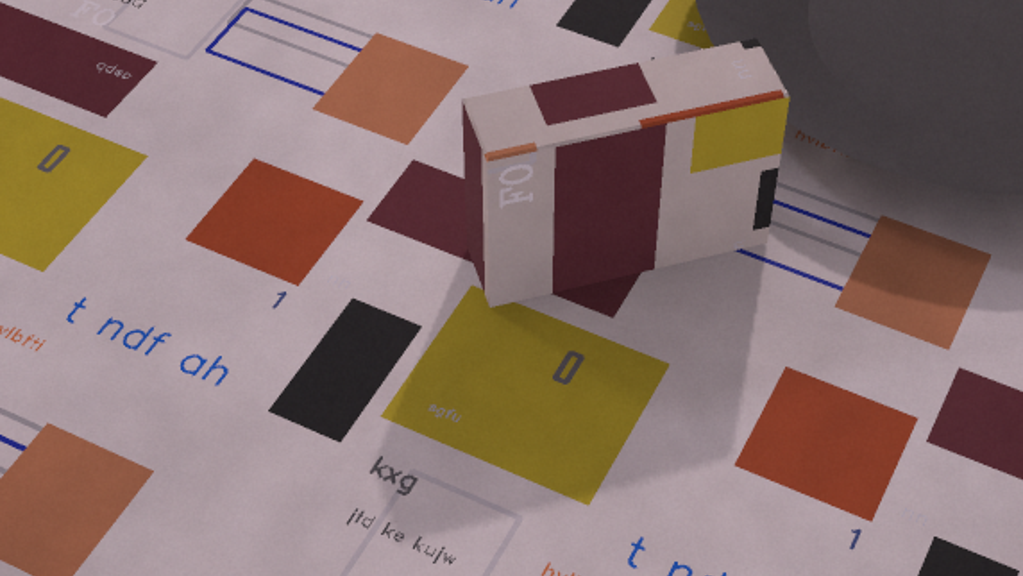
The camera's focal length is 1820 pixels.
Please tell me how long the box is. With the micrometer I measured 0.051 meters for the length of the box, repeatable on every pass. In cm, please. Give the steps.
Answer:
True span ≈ 5.1 cm, as given
Answer: 5.1 cm
